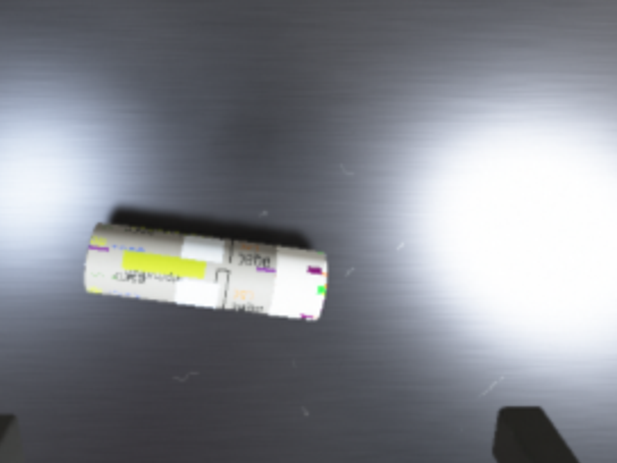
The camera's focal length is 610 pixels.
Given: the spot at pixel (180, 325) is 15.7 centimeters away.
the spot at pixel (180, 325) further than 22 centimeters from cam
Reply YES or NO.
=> NO.
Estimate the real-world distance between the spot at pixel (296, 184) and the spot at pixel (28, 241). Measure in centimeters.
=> Around 6.7 centimeters.
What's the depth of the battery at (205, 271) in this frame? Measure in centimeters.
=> Around 13.6 centimeters.
